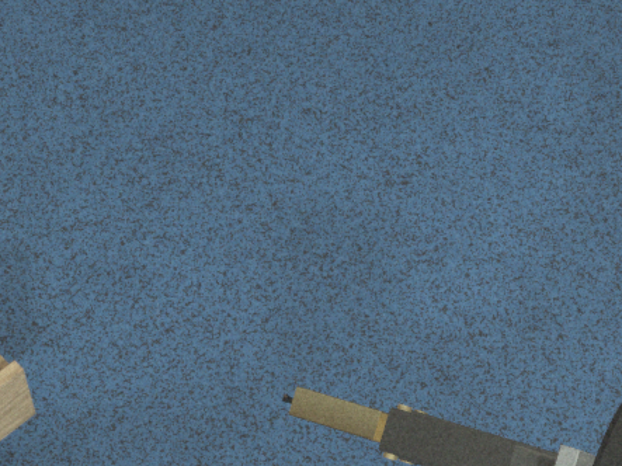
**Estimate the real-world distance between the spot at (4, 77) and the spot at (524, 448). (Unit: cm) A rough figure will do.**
142 cm.

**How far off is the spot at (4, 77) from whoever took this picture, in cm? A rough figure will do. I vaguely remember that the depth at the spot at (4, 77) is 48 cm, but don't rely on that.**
186 cm.

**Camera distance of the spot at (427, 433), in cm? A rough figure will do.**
52 cm.

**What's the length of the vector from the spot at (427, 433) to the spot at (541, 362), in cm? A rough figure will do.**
116 cm.

